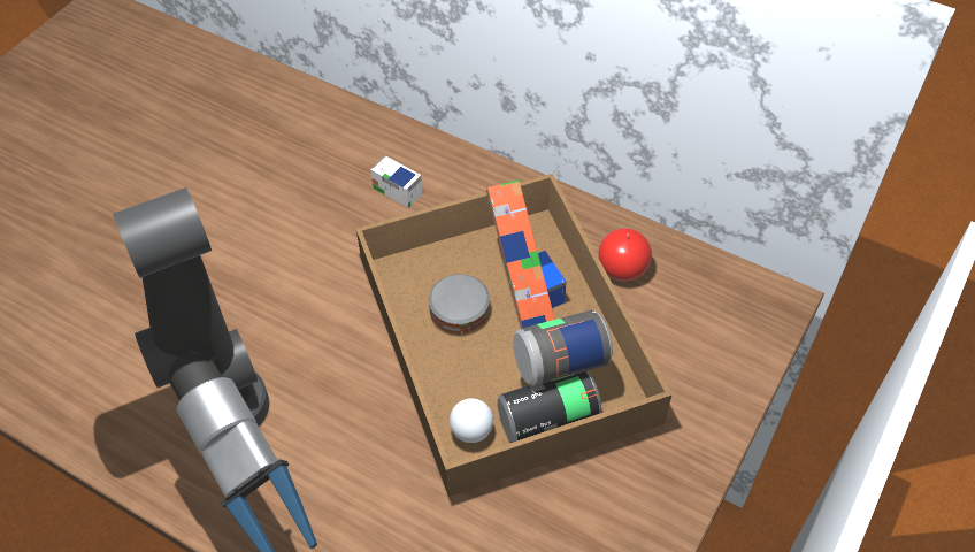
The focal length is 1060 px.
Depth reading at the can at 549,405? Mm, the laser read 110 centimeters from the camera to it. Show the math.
Distance from the camera ≈ 110.0 cm (your figure)
Answer: 110.0 cm
